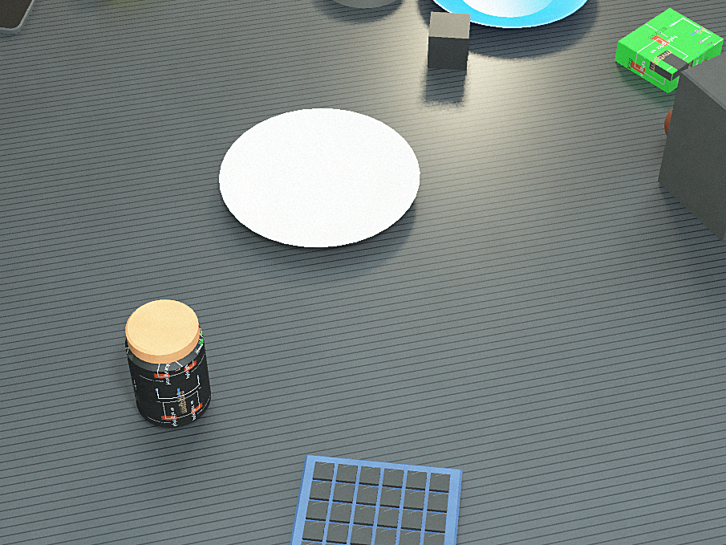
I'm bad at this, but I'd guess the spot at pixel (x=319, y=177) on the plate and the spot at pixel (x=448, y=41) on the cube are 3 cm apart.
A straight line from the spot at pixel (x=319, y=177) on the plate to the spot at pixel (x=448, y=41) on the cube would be 22.1 cm long.
